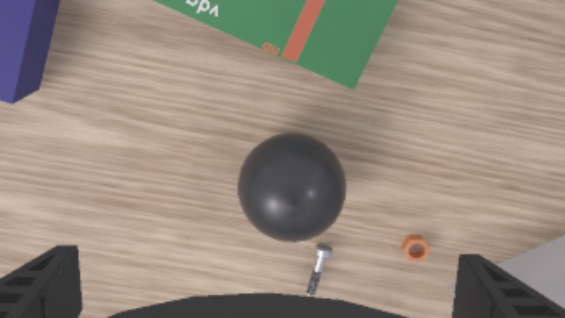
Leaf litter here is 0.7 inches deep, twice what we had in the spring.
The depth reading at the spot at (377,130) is 9.1 inches.
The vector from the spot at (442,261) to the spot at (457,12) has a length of 4 inches.
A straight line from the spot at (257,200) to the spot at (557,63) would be 5 inches long.
